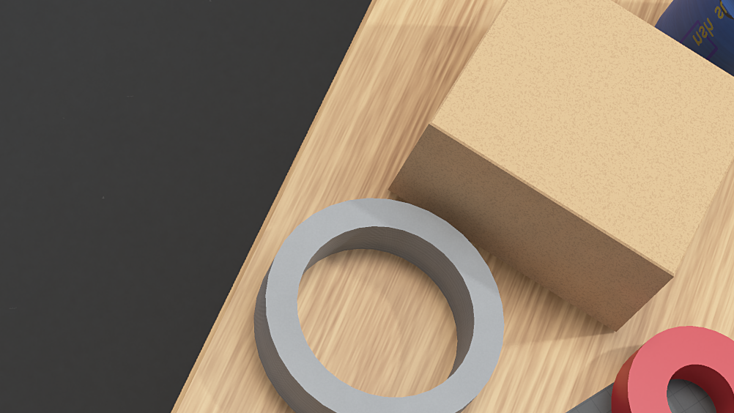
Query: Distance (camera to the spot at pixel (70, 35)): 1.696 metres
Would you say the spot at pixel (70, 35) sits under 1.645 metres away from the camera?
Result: No
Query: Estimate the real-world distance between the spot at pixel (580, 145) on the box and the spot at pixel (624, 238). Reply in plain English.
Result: Straight line: 0.046 metres.
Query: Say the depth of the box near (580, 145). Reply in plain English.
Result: 0.808 metres.
